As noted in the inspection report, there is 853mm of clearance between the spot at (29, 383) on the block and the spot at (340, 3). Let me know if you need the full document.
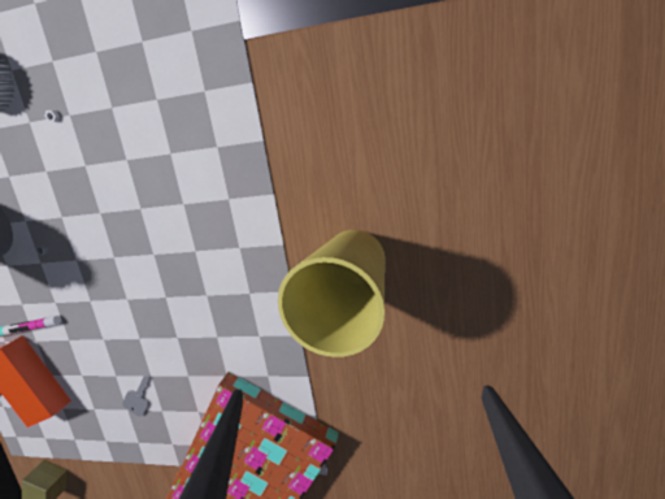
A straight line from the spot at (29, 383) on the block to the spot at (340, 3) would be 853mm long.
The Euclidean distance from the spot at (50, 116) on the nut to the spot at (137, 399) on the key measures 298mm.
